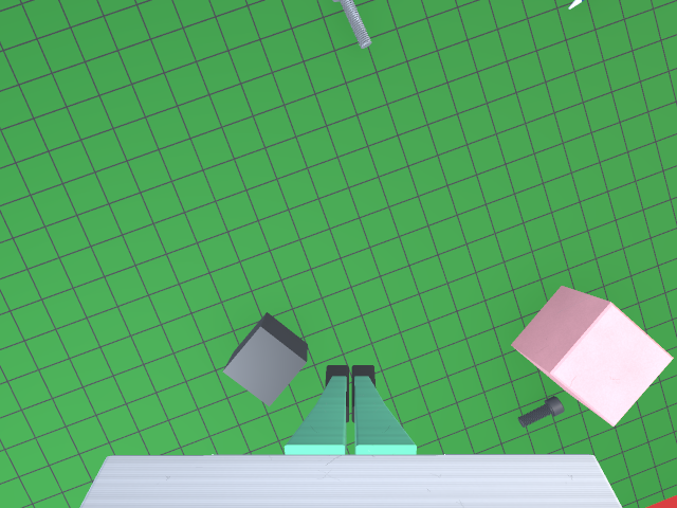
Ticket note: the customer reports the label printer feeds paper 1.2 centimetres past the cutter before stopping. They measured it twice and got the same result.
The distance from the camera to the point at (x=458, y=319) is 23.5 centimetres.
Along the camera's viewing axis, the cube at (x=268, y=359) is 20.4 centimetres out.
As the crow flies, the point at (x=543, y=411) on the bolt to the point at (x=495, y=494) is 16.6 centimetres.
